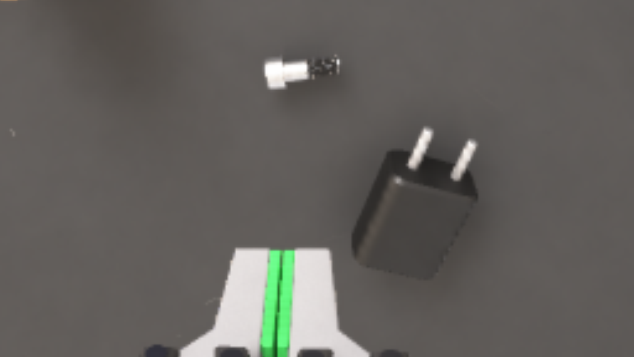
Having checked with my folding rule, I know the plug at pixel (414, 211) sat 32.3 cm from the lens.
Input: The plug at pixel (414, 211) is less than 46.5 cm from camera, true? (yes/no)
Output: Yes
